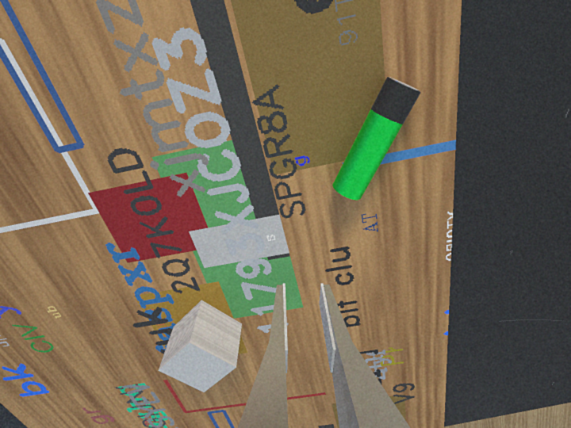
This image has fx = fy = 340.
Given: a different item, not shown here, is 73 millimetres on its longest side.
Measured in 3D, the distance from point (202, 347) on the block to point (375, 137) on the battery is 133 millimetres.
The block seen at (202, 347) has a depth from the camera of 176 millimetres.
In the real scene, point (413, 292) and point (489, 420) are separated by 1616 millimetres, point to point.
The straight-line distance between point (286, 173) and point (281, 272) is 59 millimetres.
